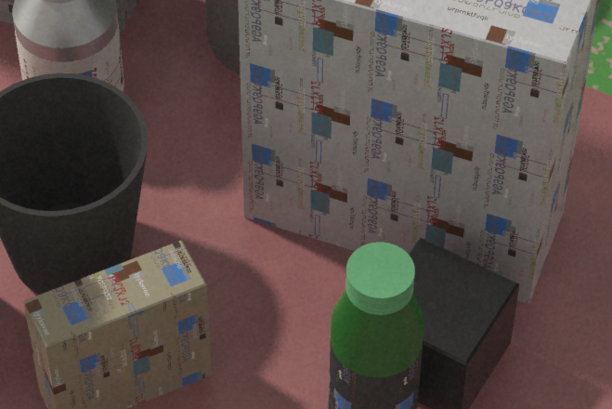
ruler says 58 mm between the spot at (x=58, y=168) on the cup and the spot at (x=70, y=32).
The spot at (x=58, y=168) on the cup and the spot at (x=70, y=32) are 58 mm apart.
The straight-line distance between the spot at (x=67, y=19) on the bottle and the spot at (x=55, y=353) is 156 mm.
